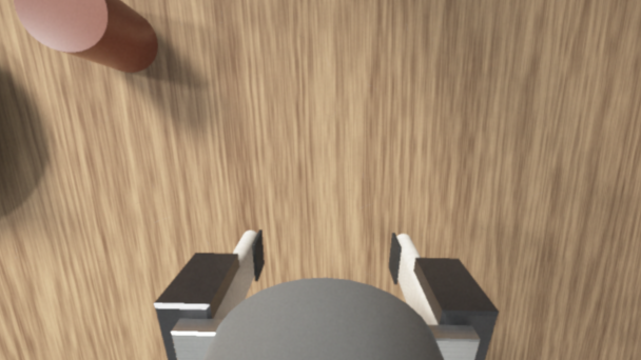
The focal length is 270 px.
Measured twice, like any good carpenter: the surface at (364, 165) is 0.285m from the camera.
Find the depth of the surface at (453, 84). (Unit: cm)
27.8
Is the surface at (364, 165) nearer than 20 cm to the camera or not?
No
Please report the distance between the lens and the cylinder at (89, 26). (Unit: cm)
17.6
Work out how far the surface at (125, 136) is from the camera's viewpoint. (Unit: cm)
25.4
